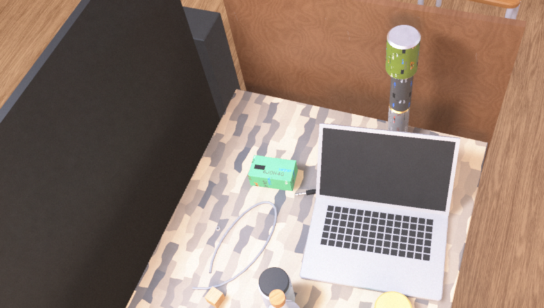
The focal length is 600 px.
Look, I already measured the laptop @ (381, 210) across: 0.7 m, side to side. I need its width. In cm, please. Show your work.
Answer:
Real size = 70.0 cm (as stated)
No estimate is needed, so the answer is 70.0 cm.
